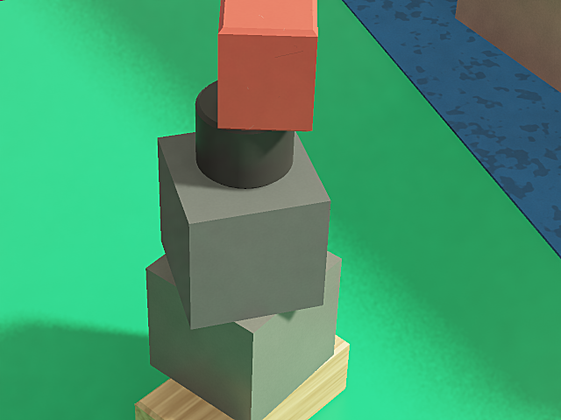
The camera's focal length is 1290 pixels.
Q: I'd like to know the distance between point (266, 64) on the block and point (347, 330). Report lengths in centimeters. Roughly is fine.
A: Approx. 18 centimetres
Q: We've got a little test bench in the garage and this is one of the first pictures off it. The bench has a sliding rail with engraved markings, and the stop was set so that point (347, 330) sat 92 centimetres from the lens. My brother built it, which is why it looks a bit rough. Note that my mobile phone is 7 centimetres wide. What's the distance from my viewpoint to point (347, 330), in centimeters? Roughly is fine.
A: 92 centimetres
